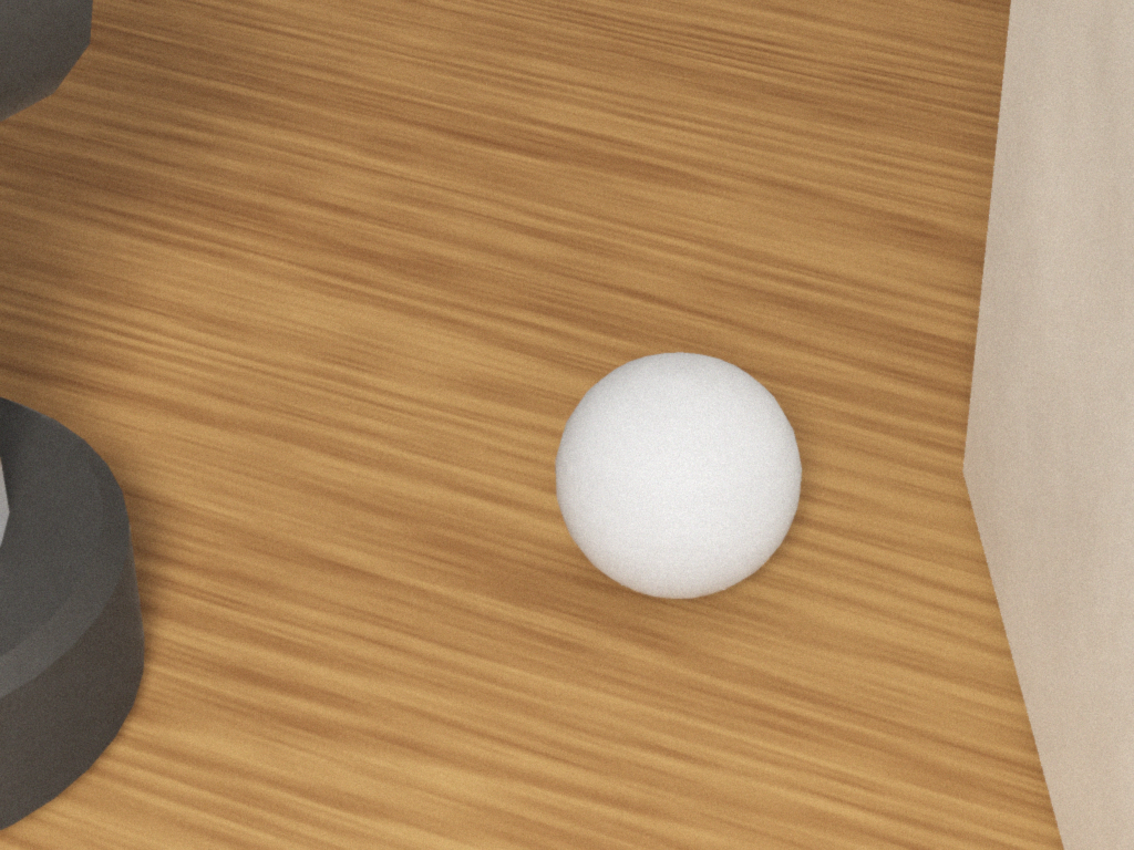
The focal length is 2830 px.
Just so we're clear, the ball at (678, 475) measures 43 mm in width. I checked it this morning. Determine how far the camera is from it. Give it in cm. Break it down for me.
Real size ≈ 4.3 cm (from the question)
Edges: (556, 475), (801, 475)
Size in the image = 801 - 556 = 245 px
Distance = focal length × real size / size in the image = 2830 × 4.3 / 245 = 49.7 cm
